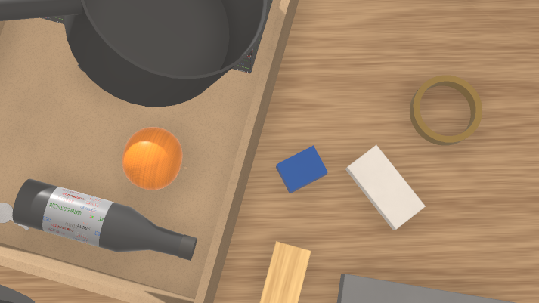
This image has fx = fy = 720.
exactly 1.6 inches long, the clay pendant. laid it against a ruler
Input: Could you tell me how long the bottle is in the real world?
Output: 9.2 inches
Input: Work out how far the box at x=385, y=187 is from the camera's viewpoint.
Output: 37.5 inches
